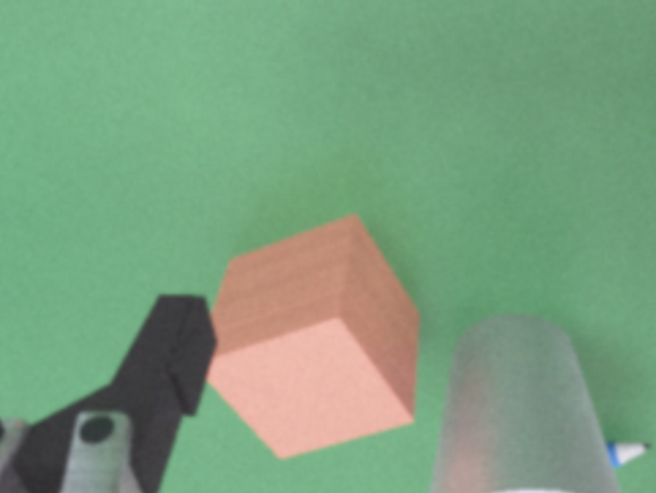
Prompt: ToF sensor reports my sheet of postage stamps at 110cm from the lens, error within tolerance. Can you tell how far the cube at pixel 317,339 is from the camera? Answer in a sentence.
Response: The camera is 24.6cm from the cube at pixel 317,339.

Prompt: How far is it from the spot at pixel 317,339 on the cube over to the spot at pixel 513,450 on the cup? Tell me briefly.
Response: 7cm

